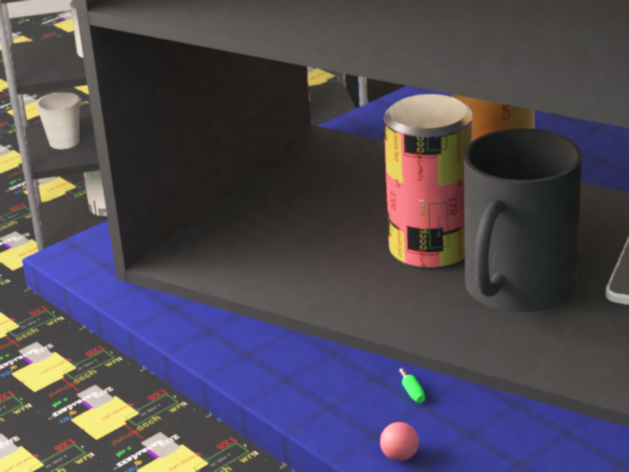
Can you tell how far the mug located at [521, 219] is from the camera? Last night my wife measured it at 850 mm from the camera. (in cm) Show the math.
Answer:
Depth = 85.0 cm (as stated)
Answer: 85.0 cm
